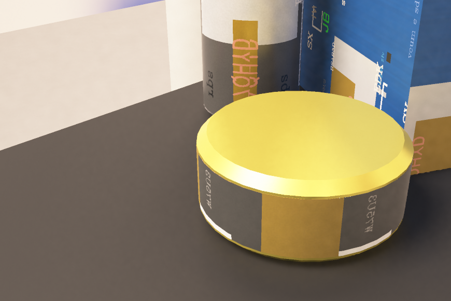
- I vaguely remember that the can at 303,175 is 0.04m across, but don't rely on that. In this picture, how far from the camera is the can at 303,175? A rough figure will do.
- The camera is separated from the can at 303,175 by 0.2m.
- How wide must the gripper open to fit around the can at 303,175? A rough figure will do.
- In reality, the can at 303,175 is 0.08m wide.
